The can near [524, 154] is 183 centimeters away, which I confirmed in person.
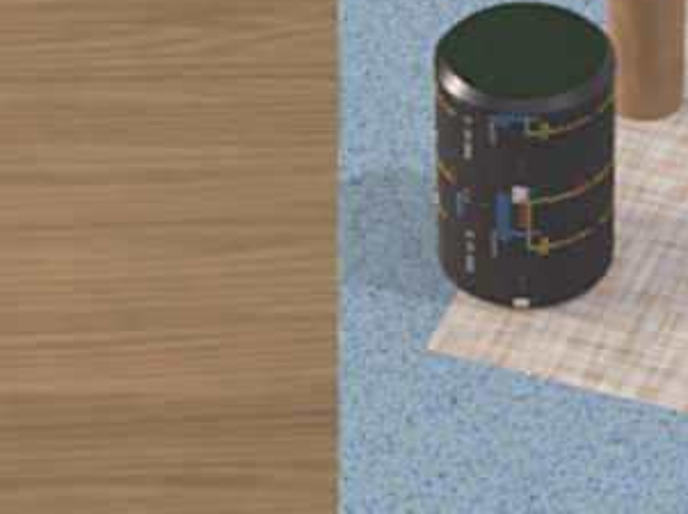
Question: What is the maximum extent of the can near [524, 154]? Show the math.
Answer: Depth ≈ 183.0 cm (as stated)
Edge pixels: (524, 1), (524, 307)
Span in pixels = 307 - 1 = 306 px
Focal length ≈ 3970 px
Actual span = depth · span in pixels / focal length = 183.0 · 306 / 3970 = 14.1 cm
